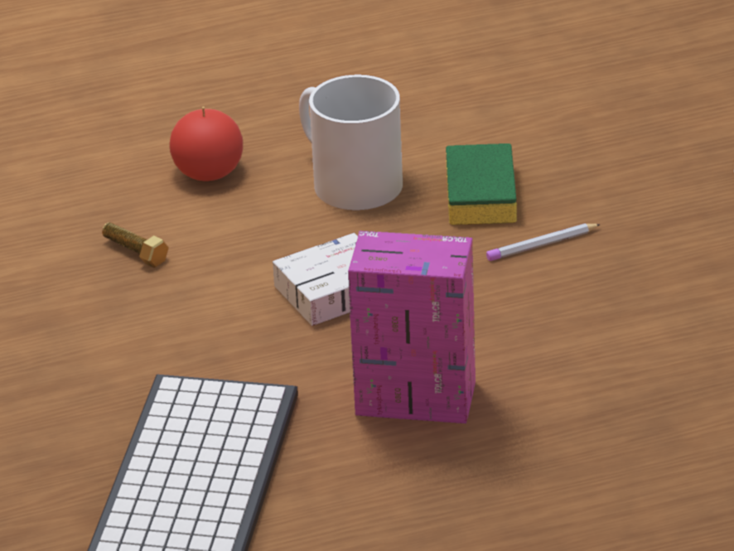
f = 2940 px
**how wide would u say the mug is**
Roughly 9 centimetres

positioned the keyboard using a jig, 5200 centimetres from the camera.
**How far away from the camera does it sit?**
5200 centimetres can't be right. It looks like about 253 centimetres.

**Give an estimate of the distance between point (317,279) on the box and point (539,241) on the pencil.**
Roughly 22 centimetres

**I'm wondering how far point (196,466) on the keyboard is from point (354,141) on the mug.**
Roughly 44 centimetres

